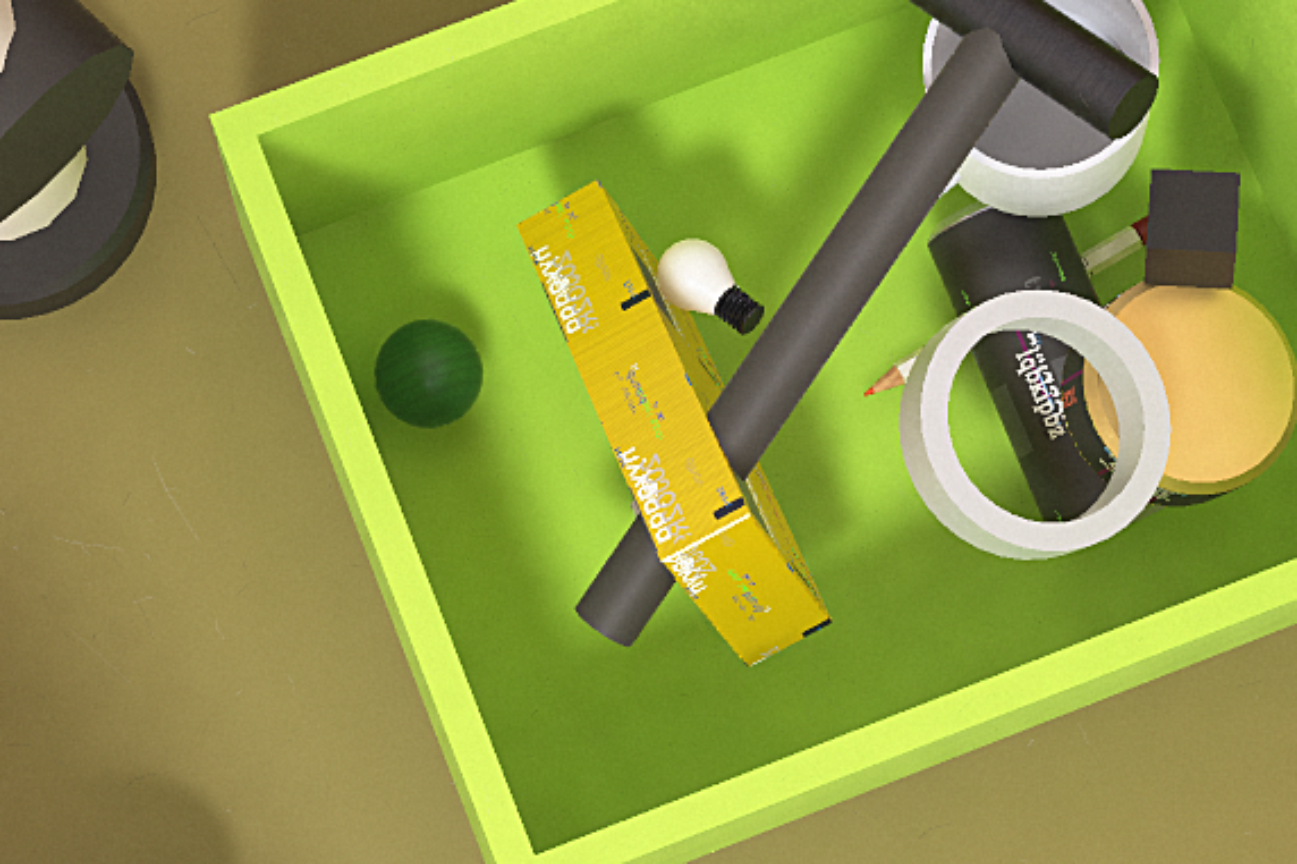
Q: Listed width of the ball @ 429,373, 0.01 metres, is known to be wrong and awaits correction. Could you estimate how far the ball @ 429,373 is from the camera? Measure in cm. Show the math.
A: Actual size ≈ 4.1 cm
Edge pixels: (375, 374), (481, 374)
Size in pixels = 481 − 375 = 106 px
Focal length ≈ 3800 px
Distance = focal length × actual size / size in pixels = 3800 × 4.1 / 106 = 147.0 cm
